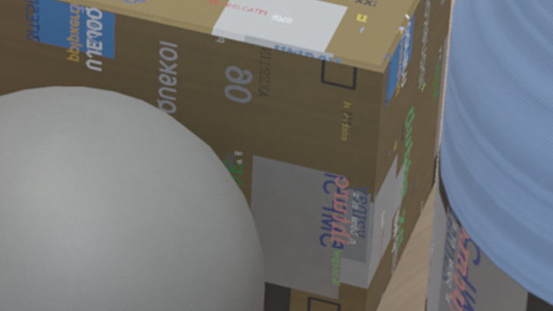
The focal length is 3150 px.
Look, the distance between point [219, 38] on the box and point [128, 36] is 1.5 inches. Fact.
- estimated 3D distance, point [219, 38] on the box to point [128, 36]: 1.5 inches
